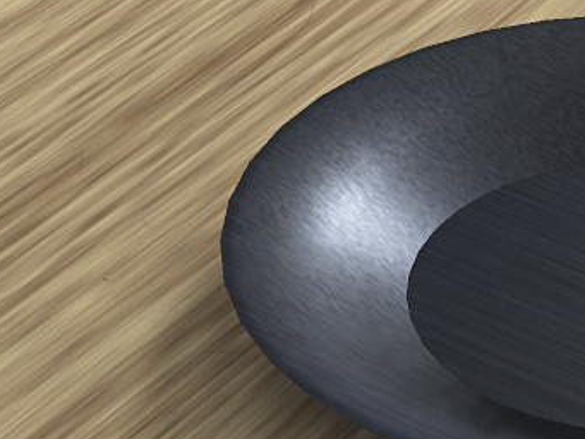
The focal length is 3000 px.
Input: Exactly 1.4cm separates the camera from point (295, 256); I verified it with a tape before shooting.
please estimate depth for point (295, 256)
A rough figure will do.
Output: I think there's been a mix-up: it looks like 62cm, not 1.4cm.
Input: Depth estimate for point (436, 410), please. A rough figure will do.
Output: 58cm.
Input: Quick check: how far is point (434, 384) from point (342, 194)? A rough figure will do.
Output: 7cm.
